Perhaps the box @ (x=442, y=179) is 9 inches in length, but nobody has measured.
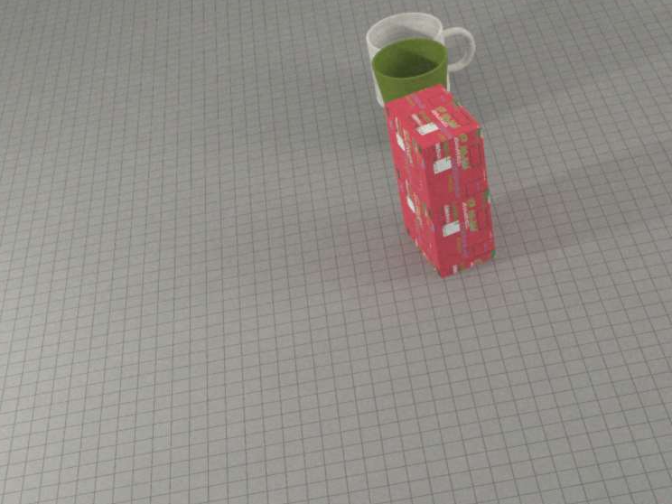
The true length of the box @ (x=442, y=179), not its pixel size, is 7 inches.
